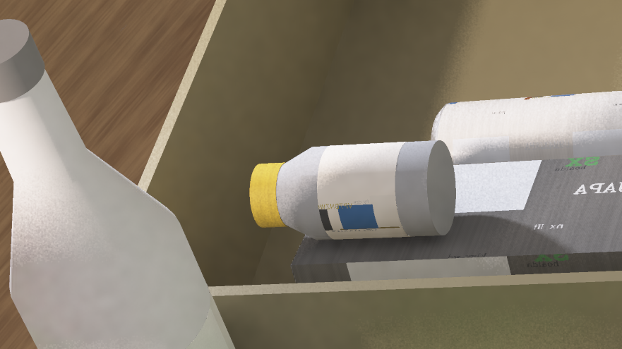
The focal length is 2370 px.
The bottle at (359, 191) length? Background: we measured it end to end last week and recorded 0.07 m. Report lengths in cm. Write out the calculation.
Real size ≈ 7.0 cm (as stated)
No estimate is needed, so the answer is 7.0 cm.
